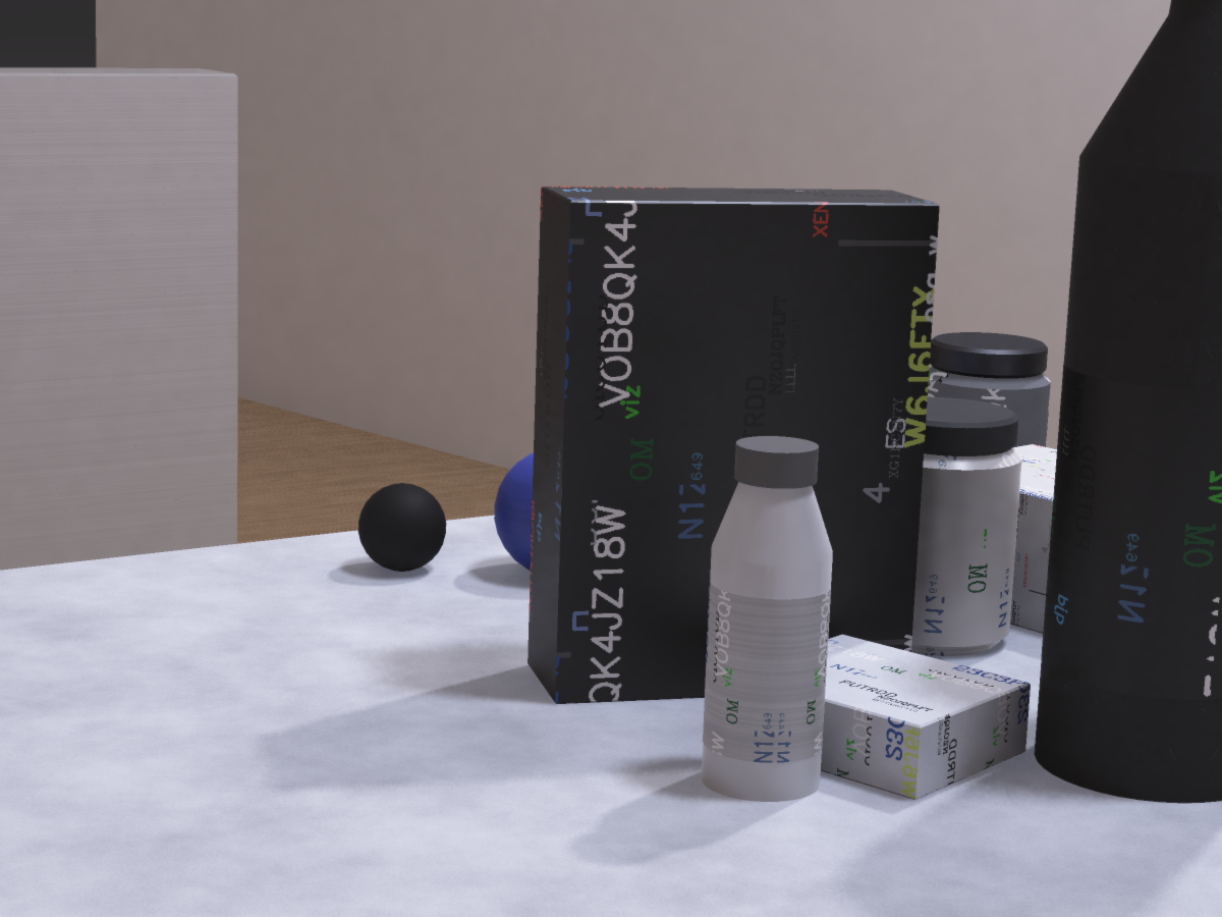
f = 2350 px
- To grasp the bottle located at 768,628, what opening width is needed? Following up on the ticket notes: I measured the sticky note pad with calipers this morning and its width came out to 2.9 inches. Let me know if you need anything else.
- 1.7 inches
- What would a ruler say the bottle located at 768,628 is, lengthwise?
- 5.2 inches
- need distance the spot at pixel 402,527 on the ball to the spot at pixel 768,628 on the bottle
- 13 inches
